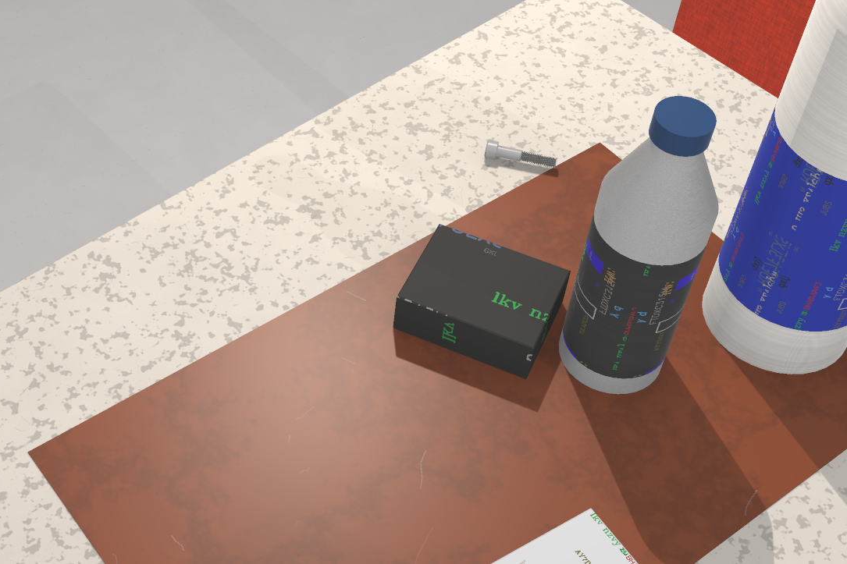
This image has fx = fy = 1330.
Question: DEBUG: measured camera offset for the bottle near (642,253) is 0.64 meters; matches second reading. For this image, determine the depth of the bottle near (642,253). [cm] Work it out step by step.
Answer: Depth: about 64.0 cm (from the question)
So the depth is 64.0 cm.
